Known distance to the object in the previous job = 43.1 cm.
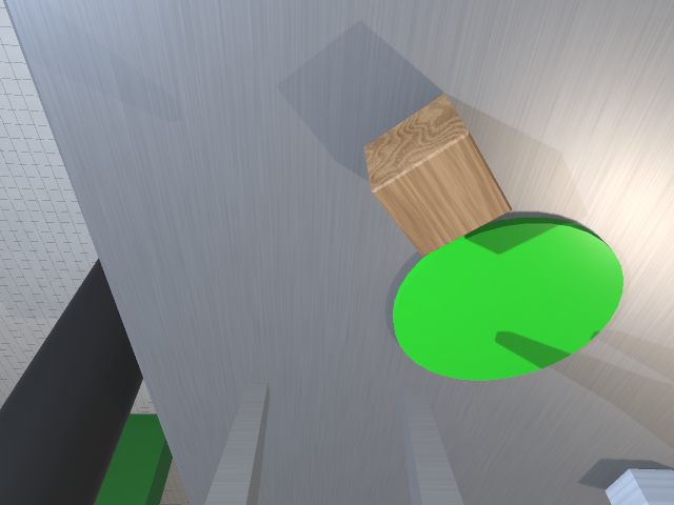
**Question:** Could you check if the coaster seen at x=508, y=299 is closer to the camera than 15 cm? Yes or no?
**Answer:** no

